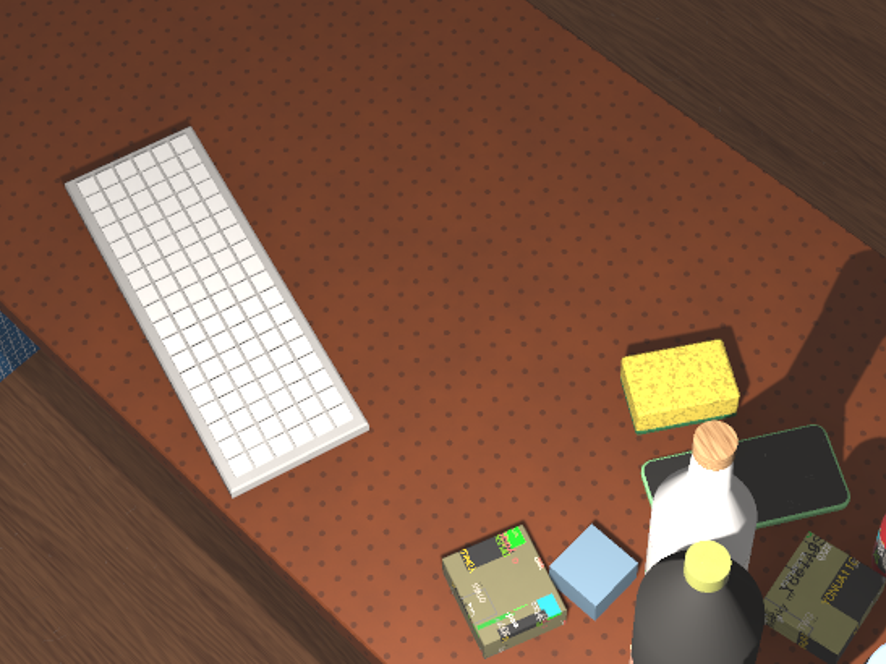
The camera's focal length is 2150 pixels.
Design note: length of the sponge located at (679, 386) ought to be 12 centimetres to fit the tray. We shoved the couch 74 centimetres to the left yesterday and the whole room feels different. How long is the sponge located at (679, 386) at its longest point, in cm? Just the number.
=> 9
